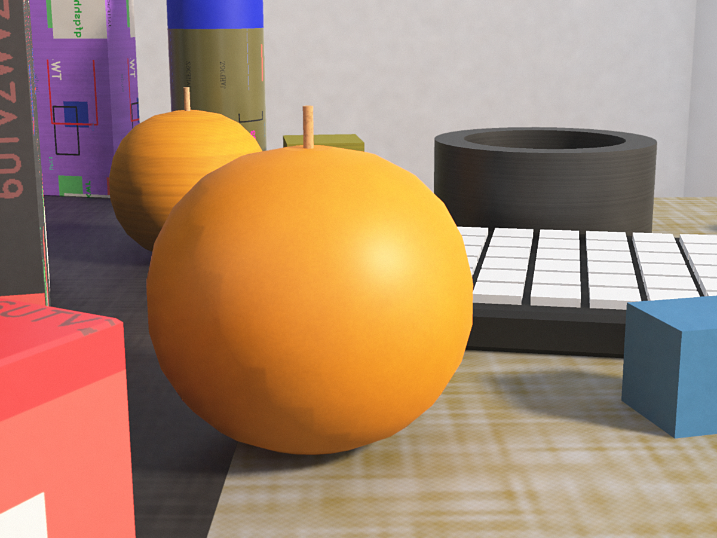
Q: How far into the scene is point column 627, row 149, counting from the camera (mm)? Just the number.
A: 475
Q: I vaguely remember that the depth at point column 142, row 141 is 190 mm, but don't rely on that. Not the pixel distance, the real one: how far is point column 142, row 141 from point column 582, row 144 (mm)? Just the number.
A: 222
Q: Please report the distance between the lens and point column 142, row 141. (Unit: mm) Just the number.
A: 455
